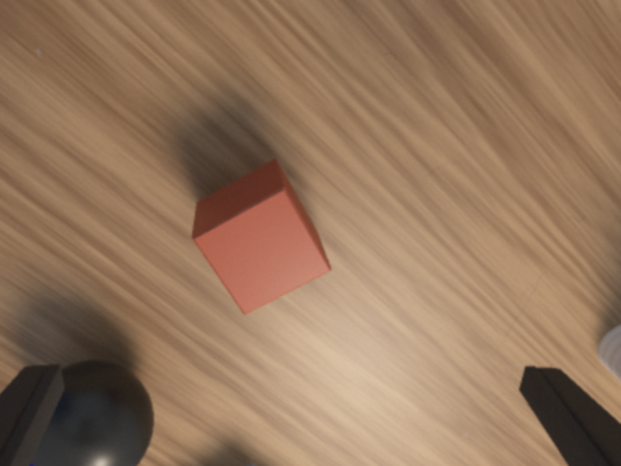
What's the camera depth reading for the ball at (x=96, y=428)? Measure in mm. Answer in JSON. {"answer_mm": 154}
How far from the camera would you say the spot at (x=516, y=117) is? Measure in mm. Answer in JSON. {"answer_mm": 172}
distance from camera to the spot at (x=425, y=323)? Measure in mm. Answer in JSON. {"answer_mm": 197}
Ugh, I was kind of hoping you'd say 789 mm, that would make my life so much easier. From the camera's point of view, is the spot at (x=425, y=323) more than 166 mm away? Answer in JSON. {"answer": true}
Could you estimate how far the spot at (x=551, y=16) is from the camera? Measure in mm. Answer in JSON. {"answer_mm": 161}
